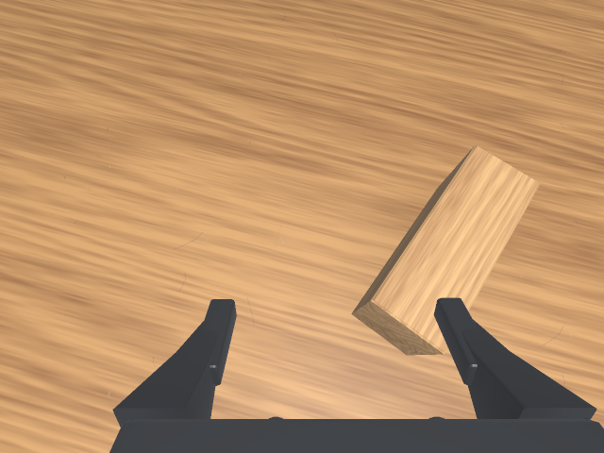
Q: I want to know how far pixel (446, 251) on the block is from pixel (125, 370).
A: 166 mm.
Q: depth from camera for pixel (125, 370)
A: 179 mm.
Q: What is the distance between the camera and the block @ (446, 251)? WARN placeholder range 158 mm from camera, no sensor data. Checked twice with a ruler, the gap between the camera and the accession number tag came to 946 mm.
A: 155 mm.
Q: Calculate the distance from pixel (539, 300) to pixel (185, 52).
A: 277 mm.
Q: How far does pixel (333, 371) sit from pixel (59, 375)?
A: 137 mm.
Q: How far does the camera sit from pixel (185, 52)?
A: 252 mm.
